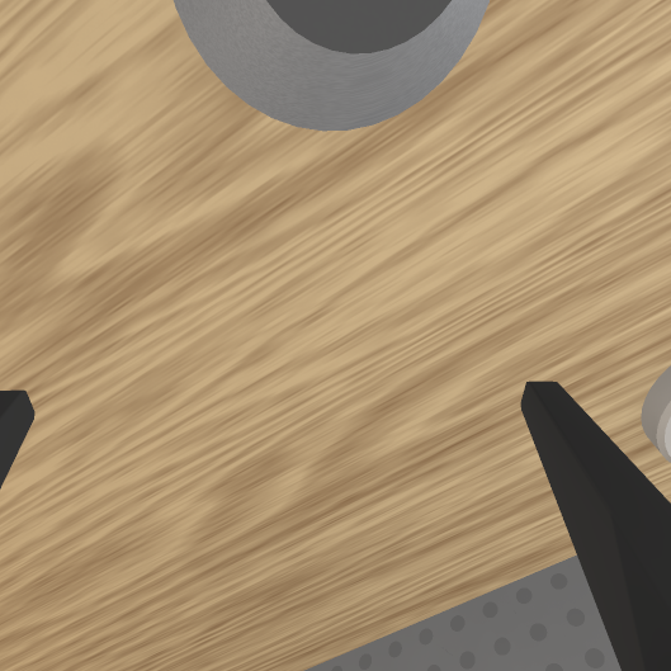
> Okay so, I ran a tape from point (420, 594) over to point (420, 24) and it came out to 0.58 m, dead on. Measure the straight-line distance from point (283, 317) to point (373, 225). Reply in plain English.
It comes to 0.092 m.
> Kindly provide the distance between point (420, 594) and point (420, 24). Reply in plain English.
You said it's 0.58 m.
